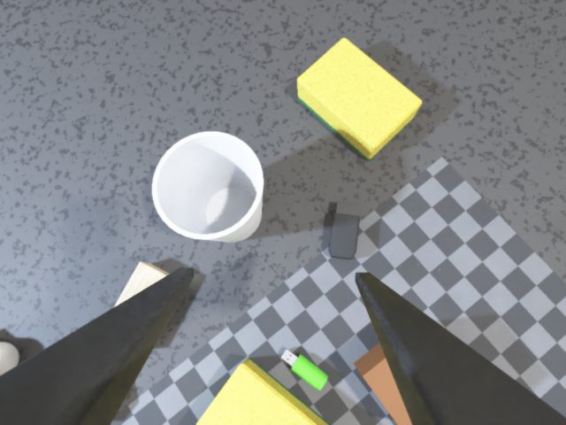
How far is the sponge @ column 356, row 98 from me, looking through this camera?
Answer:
32.7 centimeters
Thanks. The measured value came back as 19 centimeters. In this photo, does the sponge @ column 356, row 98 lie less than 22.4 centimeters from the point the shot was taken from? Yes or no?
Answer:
yes
